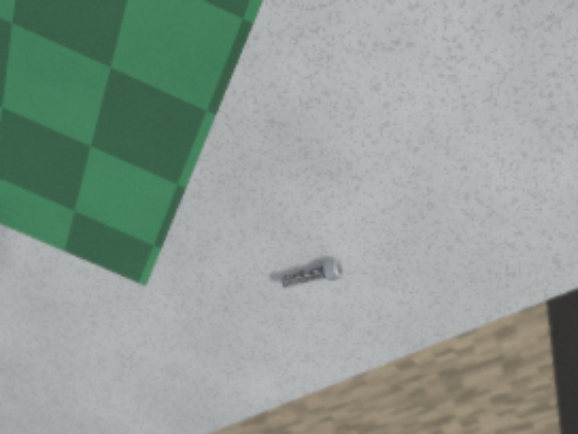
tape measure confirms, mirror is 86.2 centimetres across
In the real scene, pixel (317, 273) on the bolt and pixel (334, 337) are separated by 4.1 centimetres, point to point.
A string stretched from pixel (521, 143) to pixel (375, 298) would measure 8.2 centimetres.
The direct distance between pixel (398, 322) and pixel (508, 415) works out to 119 centimetres.
